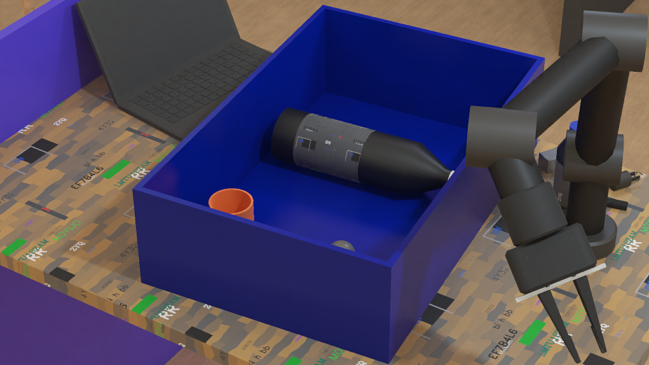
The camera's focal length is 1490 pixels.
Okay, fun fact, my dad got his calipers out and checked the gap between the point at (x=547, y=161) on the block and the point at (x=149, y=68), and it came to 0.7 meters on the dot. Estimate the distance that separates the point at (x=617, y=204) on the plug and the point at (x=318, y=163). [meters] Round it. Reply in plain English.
It comes to 0.5 meters.
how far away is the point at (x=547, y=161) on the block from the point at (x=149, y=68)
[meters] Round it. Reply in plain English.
No need to estimate: it's 0.7 meters.
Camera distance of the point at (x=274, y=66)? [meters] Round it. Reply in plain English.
Depth: 2.3 meters.
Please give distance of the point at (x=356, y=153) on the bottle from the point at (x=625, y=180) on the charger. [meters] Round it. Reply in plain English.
0.4 meters
